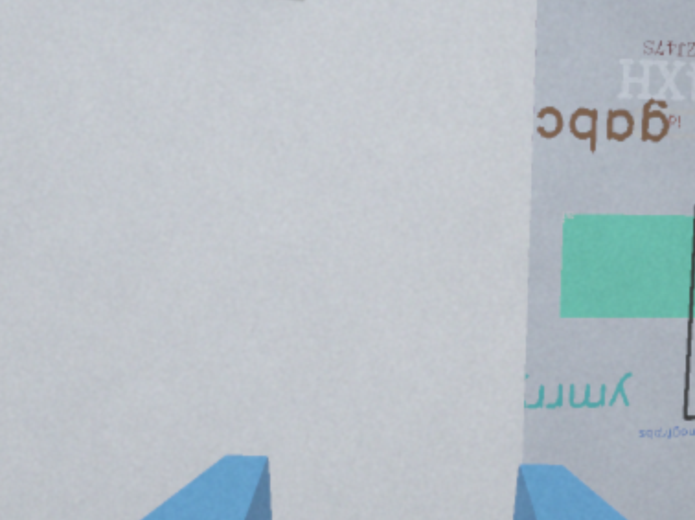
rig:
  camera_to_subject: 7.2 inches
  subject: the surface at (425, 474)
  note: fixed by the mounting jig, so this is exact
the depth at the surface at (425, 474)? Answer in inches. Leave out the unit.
7.2
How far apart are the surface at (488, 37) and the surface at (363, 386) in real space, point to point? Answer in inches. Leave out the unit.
4
